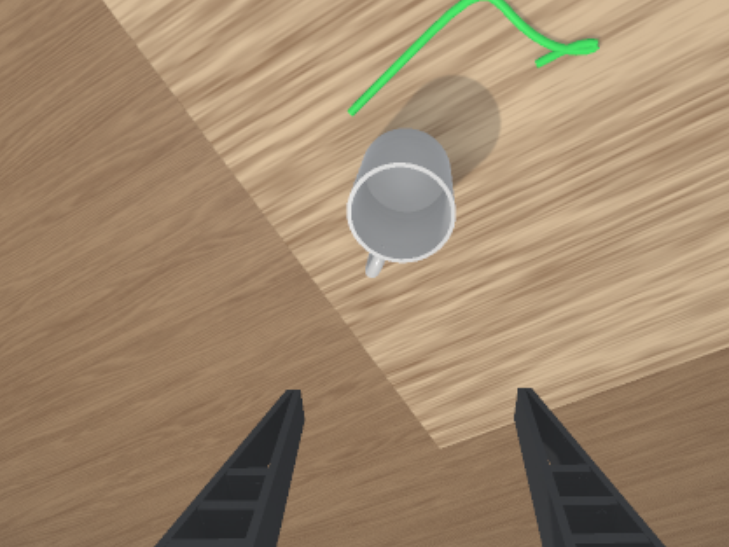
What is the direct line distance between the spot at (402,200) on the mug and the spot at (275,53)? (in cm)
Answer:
15.1 cm.
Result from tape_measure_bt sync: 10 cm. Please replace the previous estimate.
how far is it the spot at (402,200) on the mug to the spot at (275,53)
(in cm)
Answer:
10 cm.
